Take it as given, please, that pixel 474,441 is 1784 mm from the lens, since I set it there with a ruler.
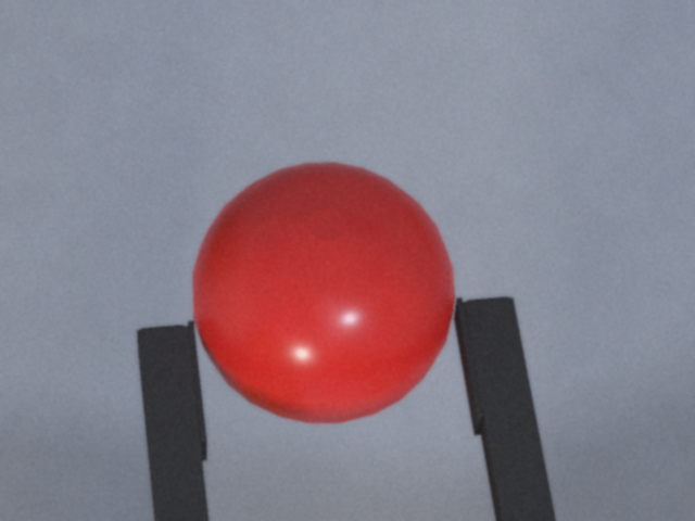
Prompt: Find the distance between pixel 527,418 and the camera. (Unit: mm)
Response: approximately 798 mm

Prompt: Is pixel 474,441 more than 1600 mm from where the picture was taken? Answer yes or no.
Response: yes

